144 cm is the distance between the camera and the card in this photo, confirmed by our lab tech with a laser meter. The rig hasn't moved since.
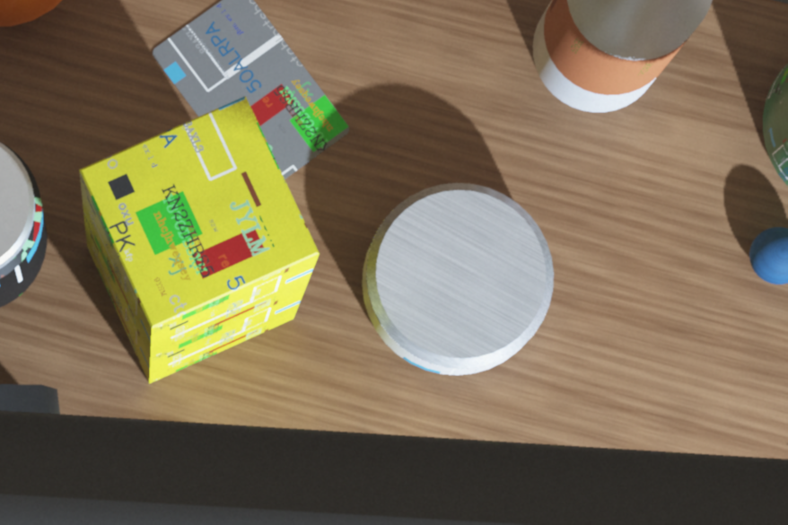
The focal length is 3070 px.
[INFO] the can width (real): 8 cm
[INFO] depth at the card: 144 cm
